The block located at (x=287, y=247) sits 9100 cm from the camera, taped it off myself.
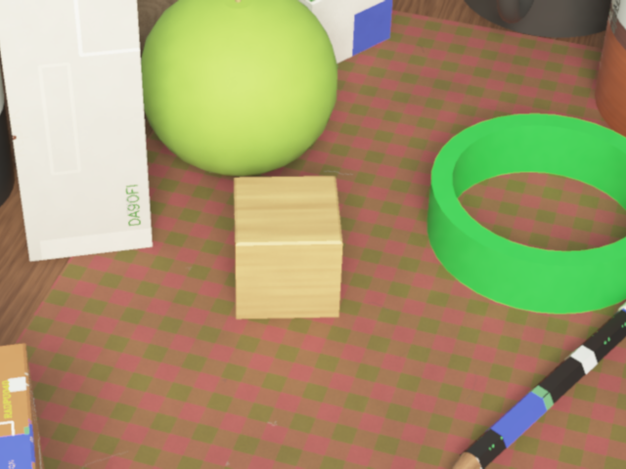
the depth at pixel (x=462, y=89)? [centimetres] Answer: 64.5 cm
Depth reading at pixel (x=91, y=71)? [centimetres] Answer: 50.2 cm
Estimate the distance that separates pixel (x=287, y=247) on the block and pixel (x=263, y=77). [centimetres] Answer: 7.4 cm
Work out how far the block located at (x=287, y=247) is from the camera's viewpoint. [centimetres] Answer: That 9100 cm doesn't fit this picture. I'd estimate 51 cm.
